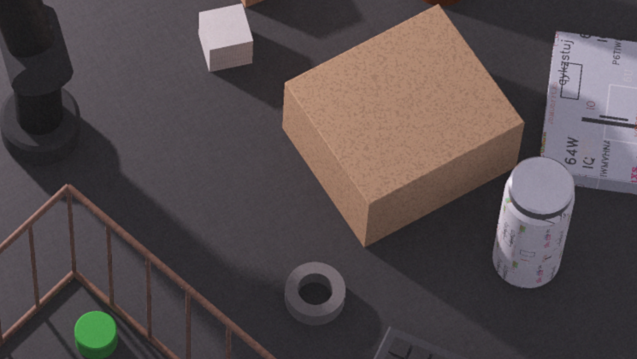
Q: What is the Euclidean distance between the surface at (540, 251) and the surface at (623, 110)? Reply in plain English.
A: The segment joining the surface at (540, 251) and the surface at (623, 110) has a length of 0.21 meters.
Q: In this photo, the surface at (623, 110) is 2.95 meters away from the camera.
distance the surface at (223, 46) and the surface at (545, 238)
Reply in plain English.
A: The segment joining the surface at (223, 46) and the surface at (545, 238) has a length of 0.37 meters.
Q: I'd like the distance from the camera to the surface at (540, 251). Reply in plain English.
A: In camera coordinates, the surface at (540, 251) has a depth of 2.81 meters.
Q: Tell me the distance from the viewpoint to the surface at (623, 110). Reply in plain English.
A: The depth of the surface at (623, 110) is 2.95 meters.
